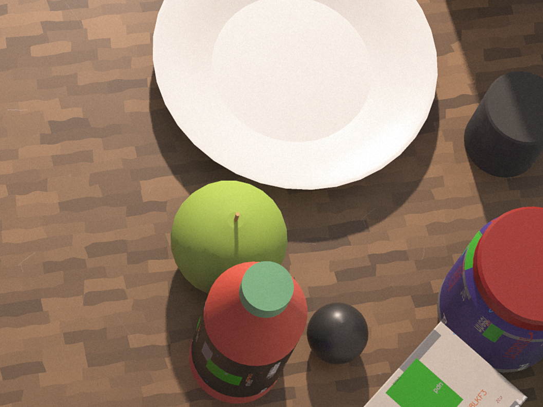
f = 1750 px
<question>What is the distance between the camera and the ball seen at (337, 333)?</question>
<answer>~1109 mm.</answer>
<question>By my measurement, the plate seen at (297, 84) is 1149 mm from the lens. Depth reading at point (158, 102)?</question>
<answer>~1134 mm.</answer>
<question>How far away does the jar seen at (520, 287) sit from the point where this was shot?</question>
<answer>~1019 mm.</answer>
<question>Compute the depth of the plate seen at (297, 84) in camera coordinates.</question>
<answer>1149 mm.</answer>
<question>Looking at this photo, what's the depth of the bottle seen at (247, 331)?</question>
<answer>~968 mm.</answer>
